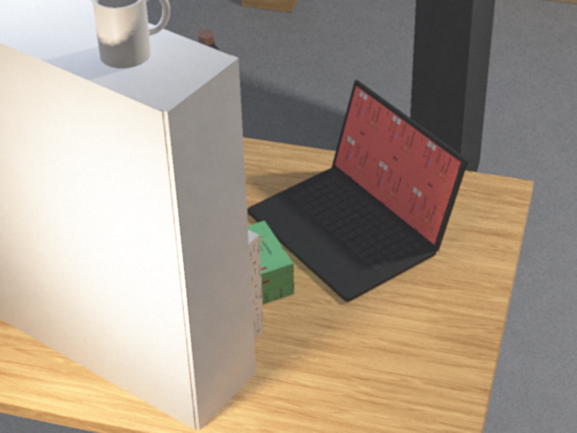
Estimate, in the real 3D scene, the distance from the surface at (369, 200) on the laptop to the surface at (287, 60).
1.83 metres

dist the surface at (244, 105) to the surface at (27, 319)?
1.95 metres

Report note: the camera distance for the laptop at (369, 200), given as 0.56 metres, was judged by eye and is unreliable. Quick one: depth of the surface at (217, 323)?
2.01 metres

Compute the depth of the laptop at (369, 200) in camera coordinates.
2.5 metres

